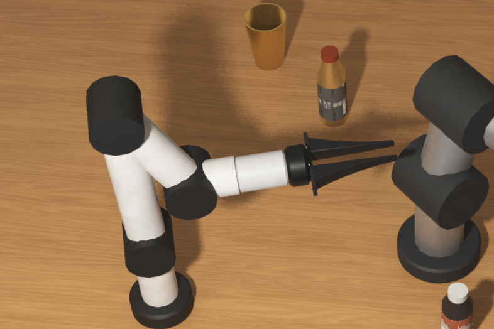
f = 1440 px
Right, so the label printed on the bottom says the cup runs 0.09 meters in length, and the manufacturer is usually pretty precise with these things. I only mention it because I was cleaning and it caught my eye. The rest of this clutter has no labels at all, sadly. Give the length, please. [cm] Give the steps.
Physical size ≈ 9.0 cm (your figure)
No estimate is needed, so the answer is 9.0 cm.
